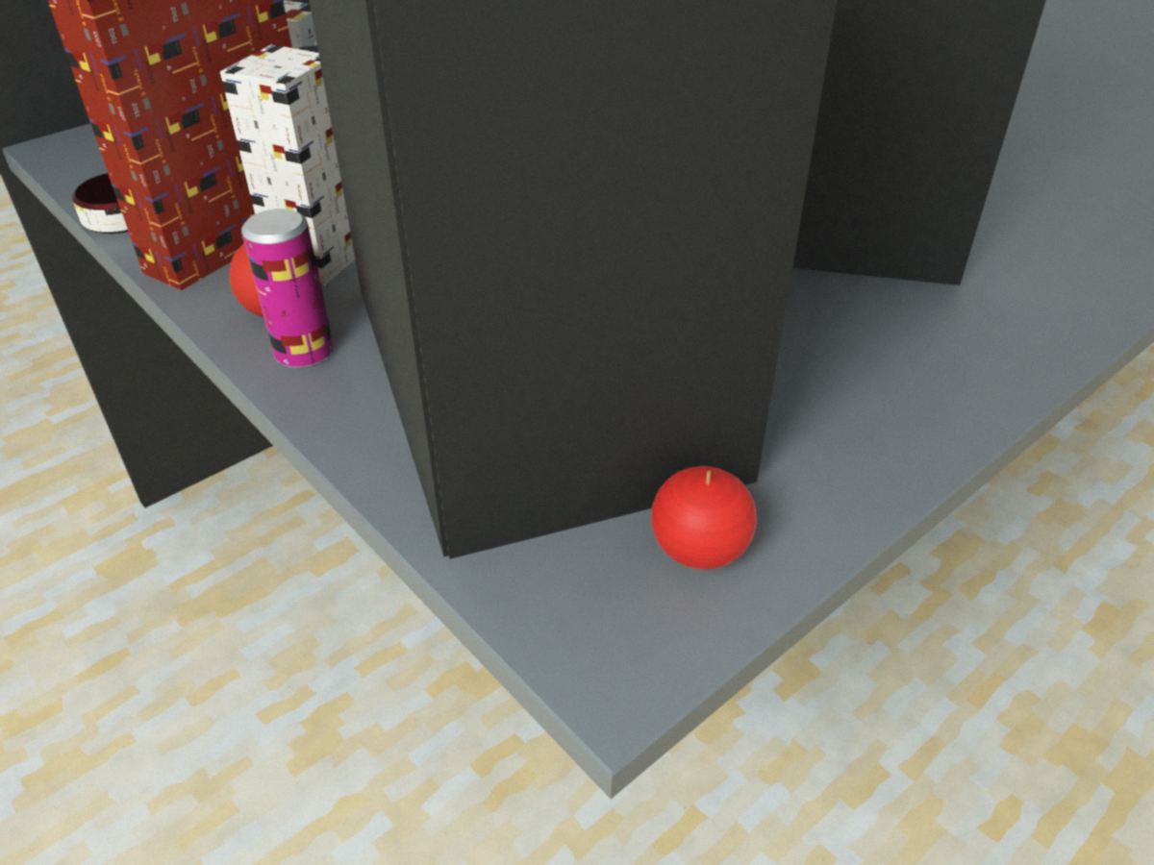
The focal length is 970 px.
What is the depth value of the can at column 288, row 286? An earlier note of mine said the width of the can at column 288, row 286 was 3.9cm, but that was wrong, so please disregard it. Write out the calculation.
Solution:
Physical size: about 5.1 cm
Edges: (258, 295), (319, 280)
Apparent size = sqrt((319 - 258)^2 + (295 - 280)^2) = 63 px
Depth = focal length * physical size / apparent size = 970 * 5.1 / 63 = 78.5 cm
